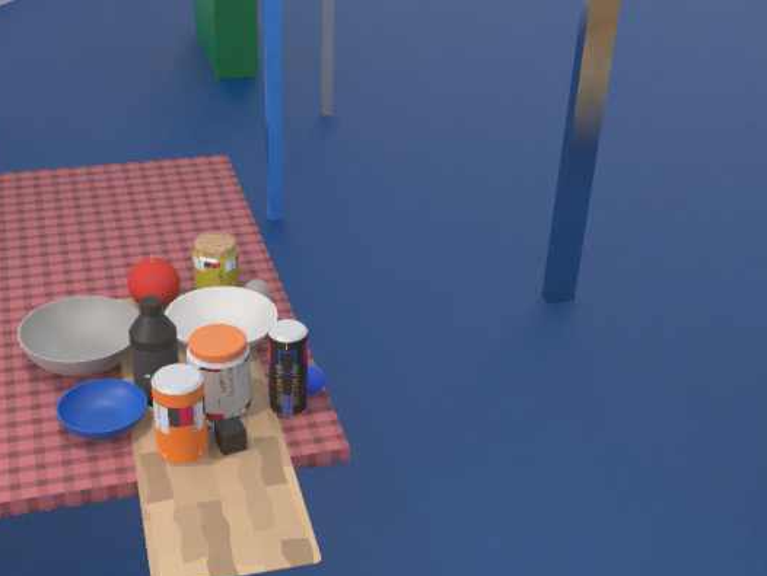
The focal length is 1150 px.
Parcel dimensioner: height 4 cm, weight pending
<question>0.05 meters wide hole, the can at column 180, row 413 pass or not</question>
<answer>no</answer>
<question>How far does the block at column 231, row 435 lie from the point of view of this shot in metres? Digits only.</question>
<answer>1.52</answer>
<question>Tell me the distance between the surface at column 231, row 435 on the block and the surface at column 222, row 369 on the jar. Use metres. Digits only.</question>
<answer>0.09</answer>
